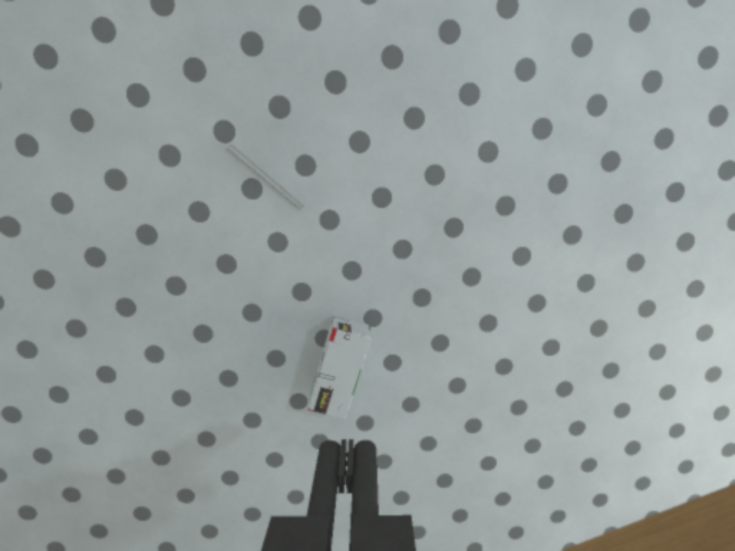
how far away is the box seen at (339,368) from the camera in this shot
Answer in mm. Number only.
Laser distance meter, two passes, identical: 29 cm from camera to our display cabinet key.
250
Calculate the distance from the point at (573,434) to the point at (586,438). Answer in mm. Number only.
12
